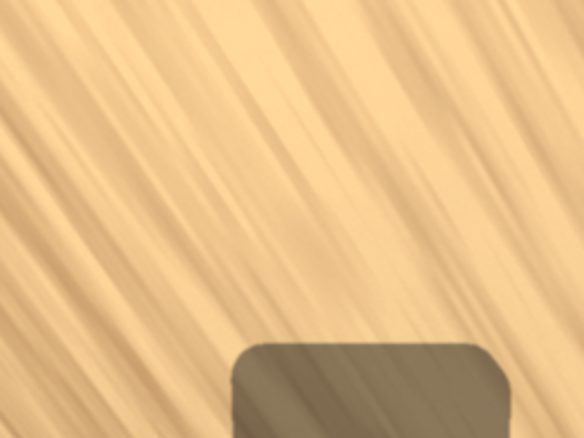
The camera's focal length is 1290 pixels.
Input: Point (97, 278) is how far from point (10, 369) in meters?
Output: 0.024 m
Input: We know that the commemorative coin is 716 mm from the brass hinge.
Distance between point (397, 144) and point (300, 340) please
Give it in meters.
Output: 0.038 m
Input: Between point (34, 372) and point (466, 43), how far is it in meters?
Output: 0.092 m
